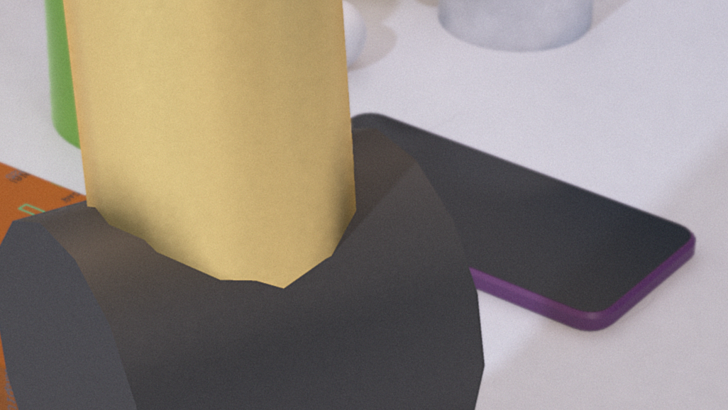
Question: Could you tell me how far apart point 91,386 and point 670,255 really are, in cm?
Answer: about 35 centimeters

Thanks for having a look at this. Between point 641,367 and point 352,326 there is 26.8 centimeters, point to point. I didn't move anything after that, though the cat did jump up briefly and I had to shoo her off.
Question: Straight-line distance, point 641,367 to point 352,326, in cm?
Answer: 26.8 centimeters

